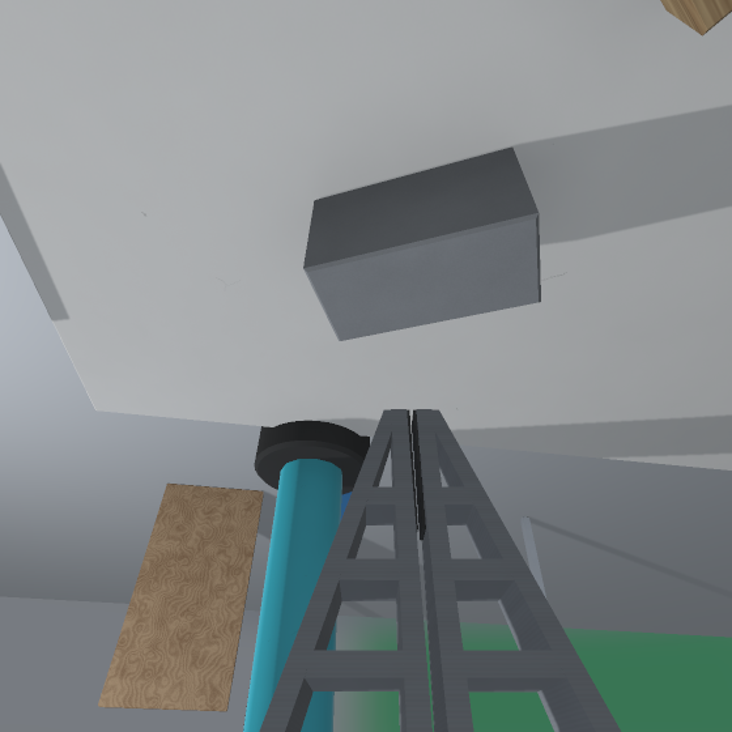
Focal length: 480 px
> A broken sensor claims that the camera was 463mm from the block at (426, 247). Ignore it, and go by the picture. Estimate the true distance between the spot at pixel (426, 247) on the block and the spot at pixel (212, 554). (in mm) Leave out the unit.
2277
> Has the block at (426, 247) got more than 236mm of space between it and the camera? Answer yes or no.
No.
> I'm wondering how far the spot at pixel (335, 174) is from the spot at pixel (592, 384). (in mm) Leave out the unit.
217
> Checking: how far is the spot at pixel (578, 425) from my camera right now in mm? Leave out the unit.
351
